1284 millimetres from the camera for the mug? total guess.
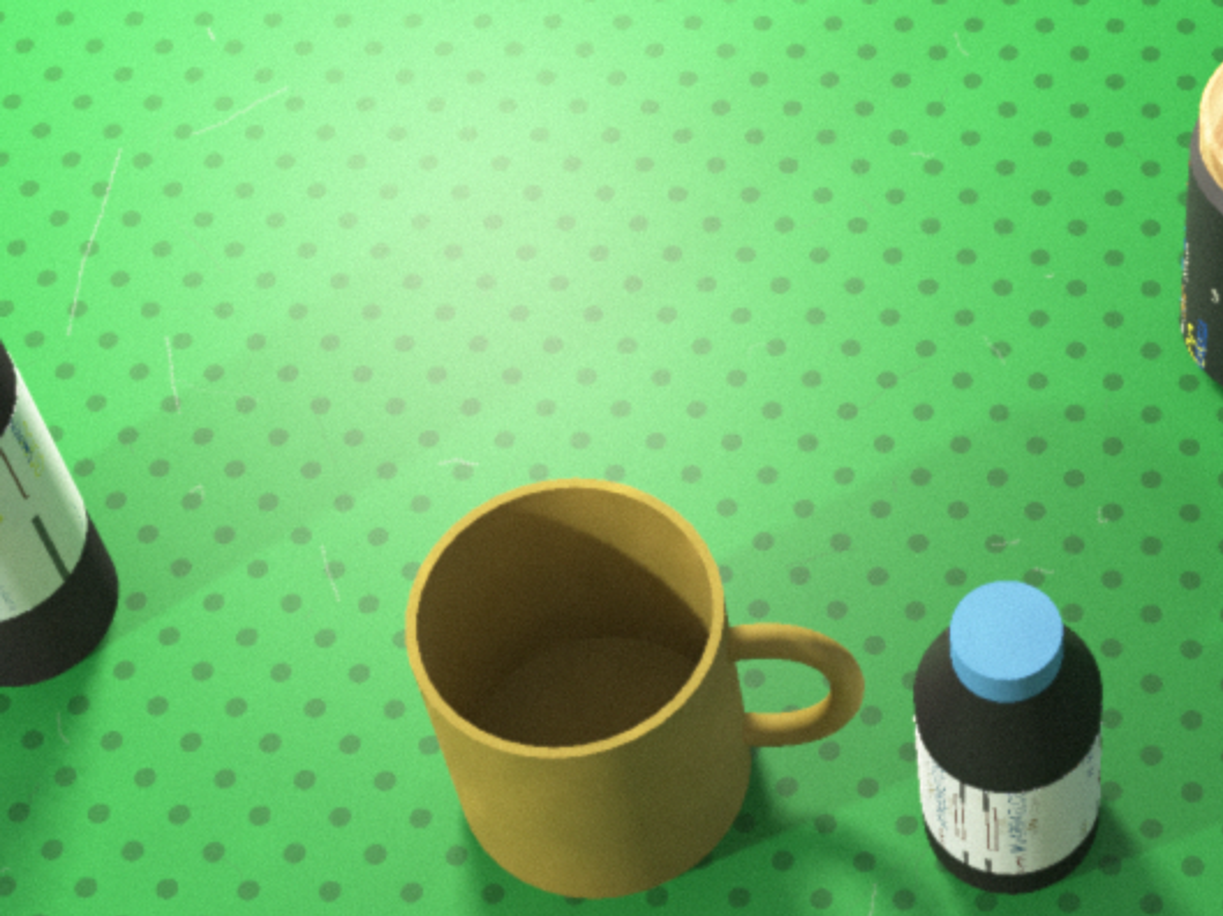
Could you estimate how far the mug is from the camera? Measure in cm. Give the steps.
Real span ≈ 12.1 cm
Opposite edges: (456, 524), (731, 820)
Span in pixels = √((731 - 456)² + (820 - 524)²) = 404 px
Focal length ≈ 3270 px
Distance from the camera = focal length × real span / span in pixels = 3270 × 12.1 / 404 = 97.9 cm
